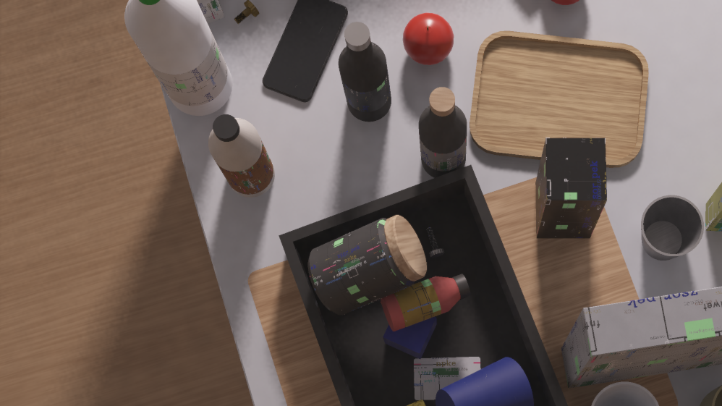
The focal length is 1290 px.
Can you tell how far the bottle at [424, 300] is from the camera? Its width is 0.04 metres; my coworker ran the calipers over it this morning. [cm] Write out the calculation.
True span = 4.0 cm (your figure)
Endpoints: (420, 282), (432, 316)
Span in pixels = sqrt((432 - 420)**2 + (316 - 282)**2) = 36 px
Distance from the camera = focal length * true span / span in pixels = 1290 * 4.0 / 36 = 143.3 cm
